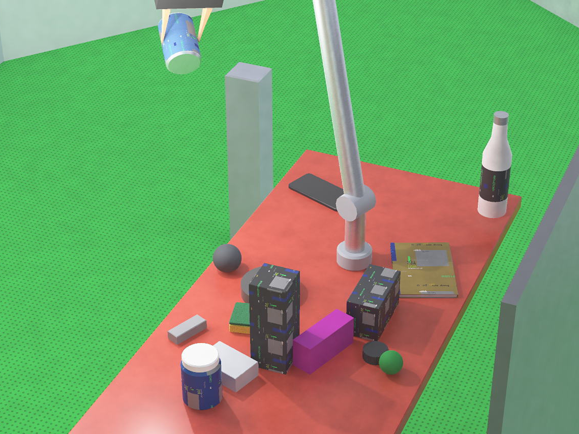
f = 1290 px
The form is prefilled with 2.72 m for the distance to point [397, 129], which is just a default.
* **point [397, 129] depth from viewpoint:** 4.77 m
